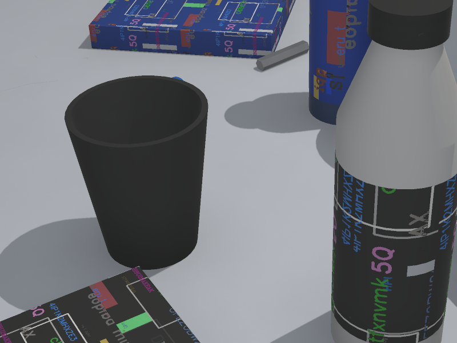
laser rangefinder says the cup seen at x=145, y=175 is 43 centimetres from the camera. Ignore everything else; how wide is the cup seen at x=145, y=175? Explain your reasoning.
Depth = 43.0 cm (given)
Edges: (88, 190), (204, 151)
Span in the image = √((204 - 88)² + (190 - 151)²) = 122 px
Focal length ≈ 870 px
Physical span = depth · span in the image / focal length = 43.0 · 122 / 870 = 6.0 cm
